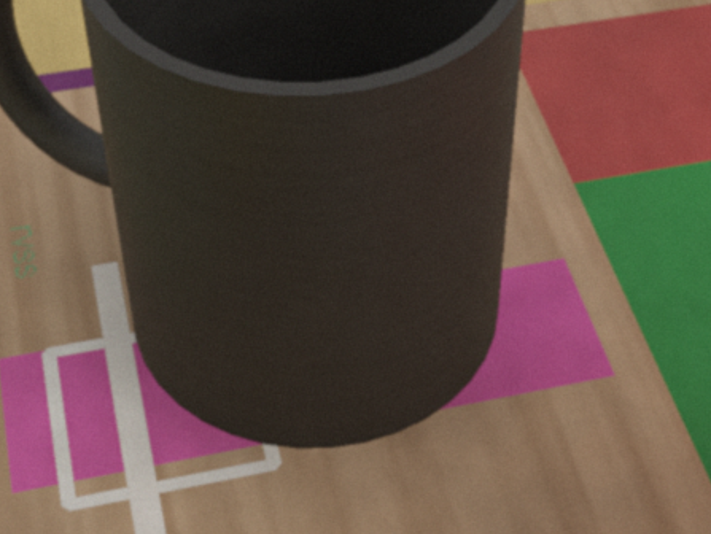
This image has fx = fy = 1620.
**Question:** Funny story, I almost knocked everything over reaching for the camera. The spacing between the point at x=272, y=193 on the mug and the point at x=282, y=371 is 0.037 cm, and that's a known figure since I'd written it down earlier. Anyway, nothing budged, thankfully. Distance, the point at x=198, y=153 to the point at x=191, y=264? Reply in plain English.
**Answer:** It's about 2.8 cm.

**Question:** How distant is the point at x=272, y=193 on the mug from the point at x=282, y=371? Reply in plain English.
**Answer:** About 4.5 cm, going by the photo. Is 0.037 cm a typo?

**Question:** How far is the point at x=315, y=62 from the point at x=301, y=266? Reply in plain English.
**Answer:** 7.4 cm

